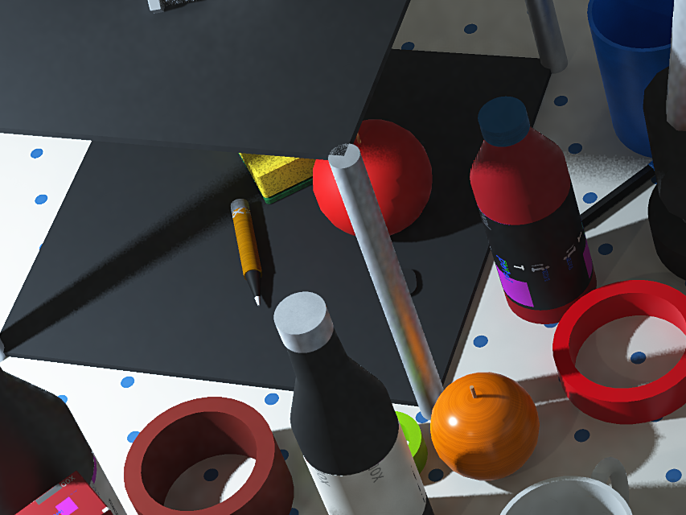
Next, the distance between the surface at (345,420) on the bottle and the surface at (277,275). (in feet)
1 ft

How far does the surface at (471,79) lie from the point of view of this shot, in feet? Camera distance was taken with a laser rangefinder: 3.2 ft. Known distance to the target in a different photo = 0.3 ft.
3.2 ft

